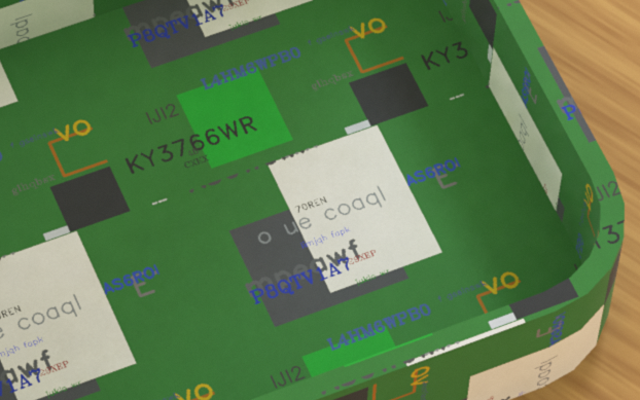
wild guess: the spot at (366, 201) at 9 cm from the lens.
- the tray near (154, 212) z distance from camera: 93 cm.
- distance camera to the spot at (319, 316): 92 cm.
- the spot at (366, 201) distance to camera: 94 cm.
